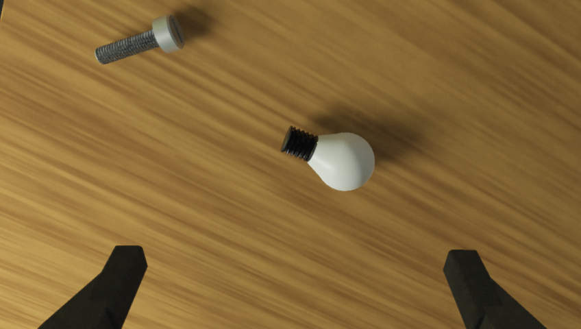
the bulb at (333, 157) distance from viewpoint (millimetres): 176
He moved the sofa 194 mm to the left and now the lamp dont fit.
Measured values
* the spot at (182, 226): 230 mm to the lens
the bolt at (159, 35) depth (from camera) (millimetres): 165
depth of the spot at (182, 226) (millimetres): 230
